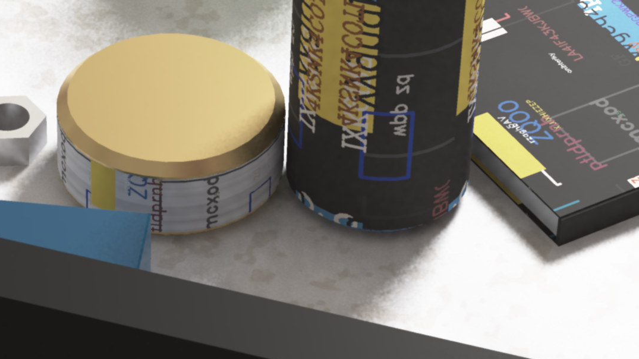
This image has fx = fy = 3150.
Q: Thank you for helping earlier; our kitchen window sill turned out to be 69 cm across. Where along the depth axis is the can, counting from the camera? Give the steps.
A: Real size ~ 8.4 cm
Endpoints: (57, 134), (285, 134)
Size in pixels = 285 - 57 = 228 px
Distance from the camera = focal length * real size / size in pixels = 3150 * 8.4 / 228 = 116.1 cm
